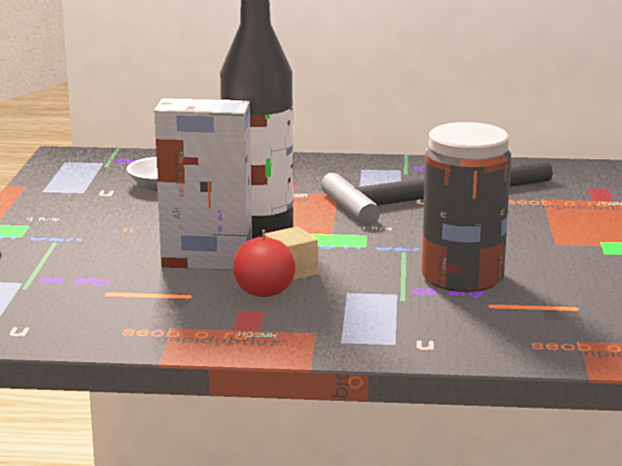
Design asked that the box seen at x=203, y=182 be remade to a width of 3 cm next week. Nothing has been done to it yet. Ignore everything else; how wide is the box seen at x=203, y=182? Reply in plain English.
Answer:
roughly 9 cm
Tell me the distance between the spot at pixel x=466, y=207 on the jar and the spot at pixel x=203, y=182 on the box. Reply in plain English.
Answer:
I get 26 cm.
